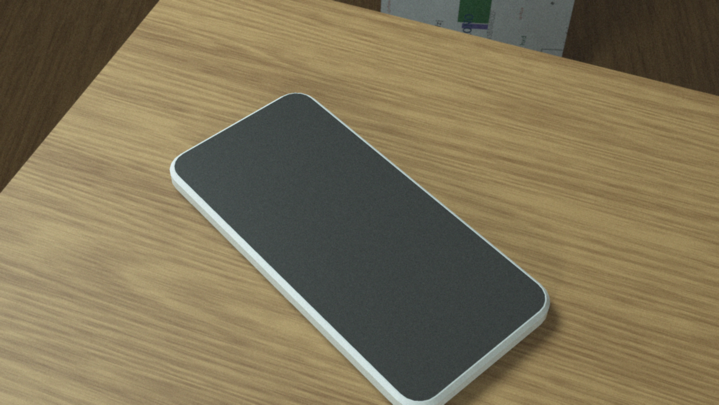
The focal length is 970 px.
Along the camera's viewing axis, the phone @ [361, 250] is 36 centimetres out.
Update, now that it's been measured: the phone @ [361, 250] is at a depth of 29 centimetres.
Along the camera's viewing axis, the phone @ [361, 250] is 29 centimetres out.
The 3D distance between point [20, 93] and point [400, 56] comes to 187 centimetres.
